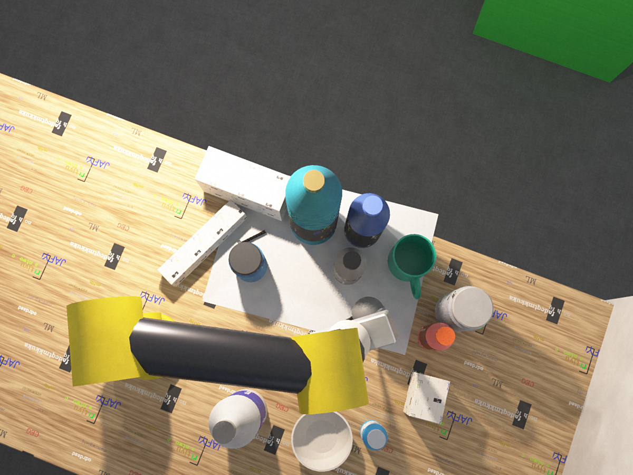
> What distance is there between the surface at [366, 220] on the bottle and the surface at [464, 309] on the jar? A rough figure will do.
About 22 centimetres
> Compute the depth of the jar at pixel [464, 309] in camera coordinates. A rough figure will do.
About 106 centimetres
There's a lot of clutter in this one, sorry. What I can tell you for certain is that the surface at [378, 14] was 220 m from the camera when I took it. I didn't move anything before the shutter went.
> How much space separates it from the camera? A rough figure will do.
Roughly 225 centimetres. The 220 m figure must have the wrong number or unit.
